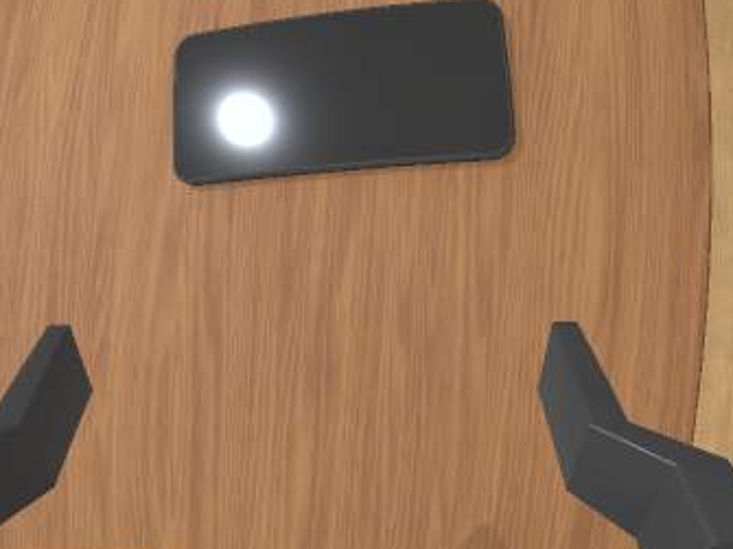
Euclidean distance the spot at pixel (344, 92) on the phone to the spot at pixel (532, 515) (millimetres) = 195
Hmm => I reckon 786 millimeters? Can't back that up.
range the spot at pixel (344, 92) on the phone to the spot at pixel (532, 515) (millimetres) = 195
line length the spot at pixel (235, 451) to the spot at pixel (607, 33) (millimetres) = 247
